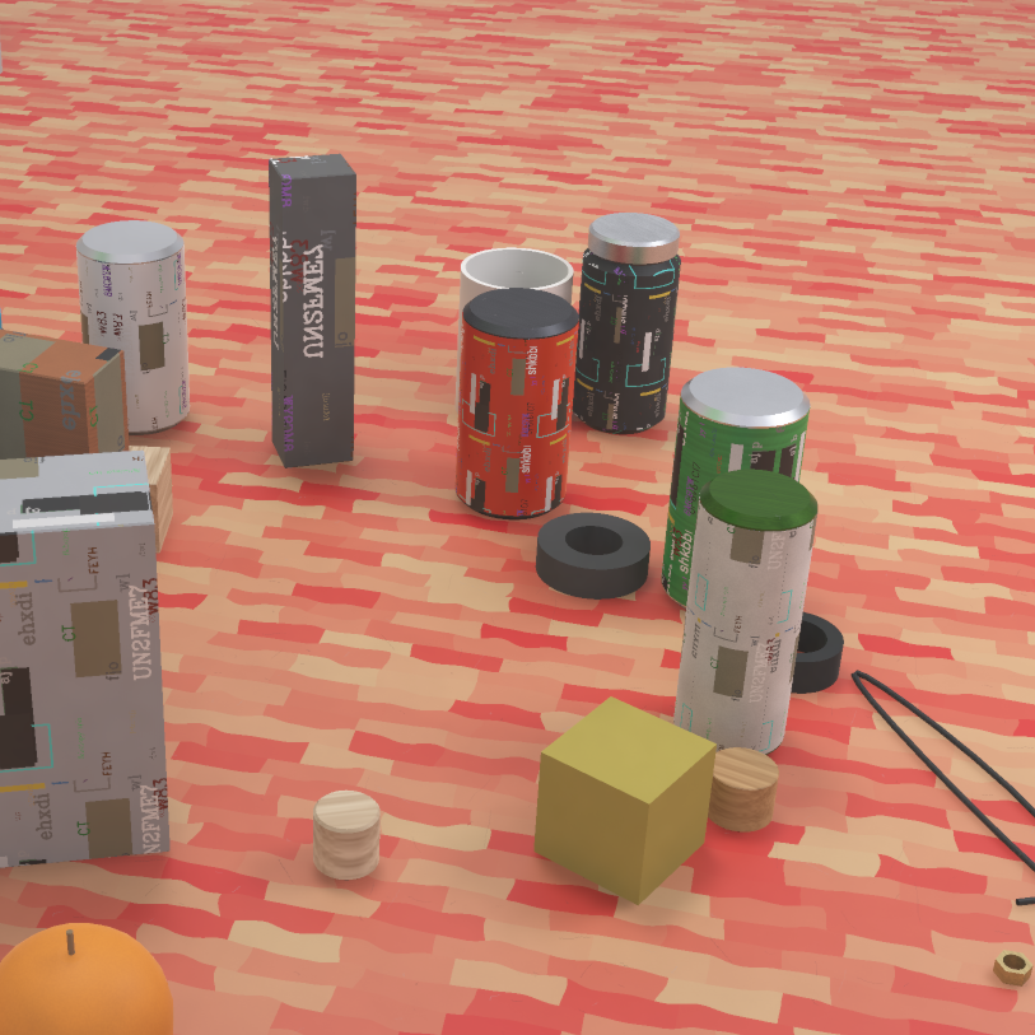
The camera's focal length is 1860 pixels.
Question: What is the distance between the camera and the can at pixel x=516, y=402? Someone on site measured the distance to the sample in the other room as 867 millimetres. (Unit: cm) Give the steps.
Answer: Physical size ≈ 6.4 cm
Endpoints: (459, 400), (572, 406)
Size in the image = √((572 − 459)² + (406 − 400)²) = 113 px
Depth = focal length × physical size / size in the image = 1860 × 6.4 / 113 = 105.3 cm
